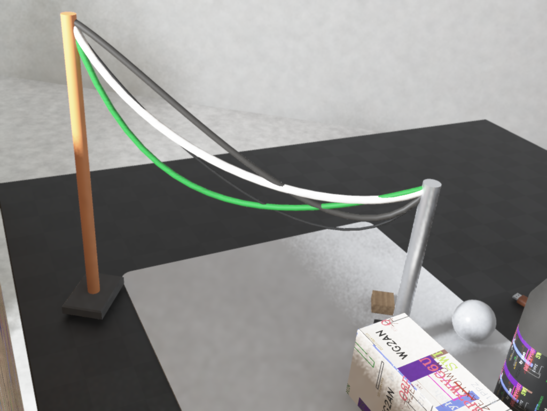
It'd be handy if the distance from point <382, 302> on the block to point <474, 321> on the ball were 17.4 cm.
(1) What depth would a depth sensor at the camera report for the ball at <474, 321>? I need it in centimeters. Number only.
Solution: 77.8
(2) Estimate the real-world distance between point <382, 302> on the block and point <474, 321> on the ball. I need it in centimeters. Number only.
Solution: 12.7
